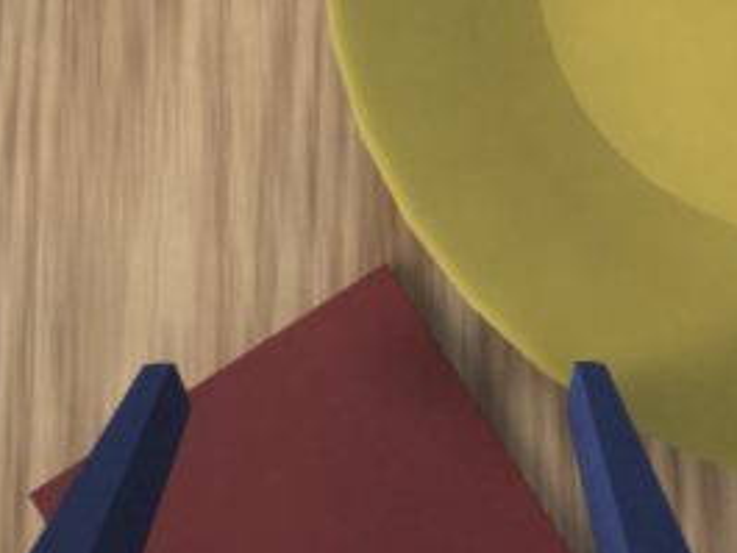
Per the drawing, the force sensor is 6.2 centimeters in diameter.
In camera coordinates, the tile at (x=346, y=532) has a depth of 15.9 centimeters.
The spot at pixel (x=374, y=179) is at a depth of 15.1 centimeters.
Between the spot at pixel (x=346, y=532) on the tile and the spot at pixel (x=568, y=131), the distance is 11.2 centimeters.
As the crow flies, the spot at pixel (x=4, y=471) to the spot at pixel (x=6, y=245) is 5.6 centimeters.
